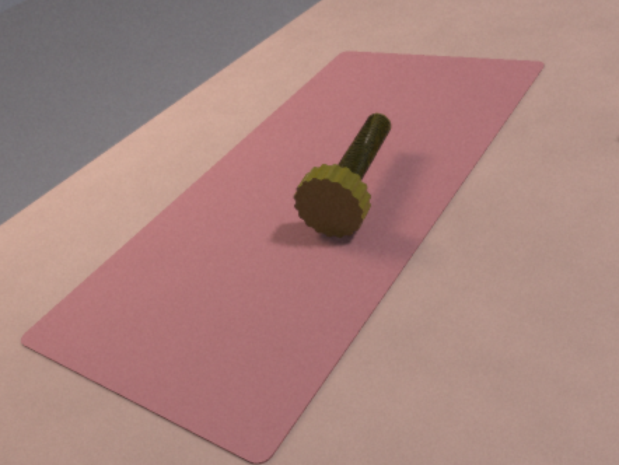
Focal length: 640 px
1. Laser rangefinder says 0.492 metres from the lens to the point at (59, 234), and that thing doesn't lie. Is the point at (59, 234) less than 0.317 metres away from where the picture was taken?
No
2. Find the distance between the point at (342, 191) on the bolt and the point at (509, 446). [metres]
0.176 metres
